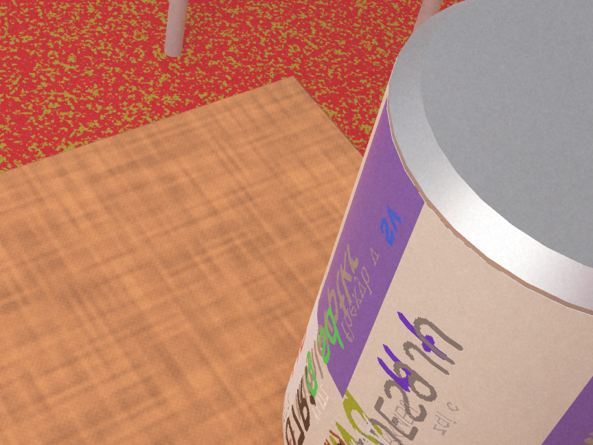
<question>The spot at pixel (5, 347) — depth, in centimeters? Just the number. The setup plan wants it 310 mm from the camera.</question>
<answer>24.5</answer>
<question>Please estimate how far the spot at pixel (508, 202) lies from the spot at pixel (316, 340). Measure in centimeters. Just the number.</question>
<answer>7</answer>
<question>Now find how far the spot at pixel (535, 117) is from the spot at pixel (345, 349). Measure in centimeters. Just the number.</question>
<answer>5.7</answer>
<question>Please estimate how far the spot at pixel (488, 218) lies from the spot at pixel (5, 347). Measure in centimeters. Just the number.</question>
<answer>13.9</answer>
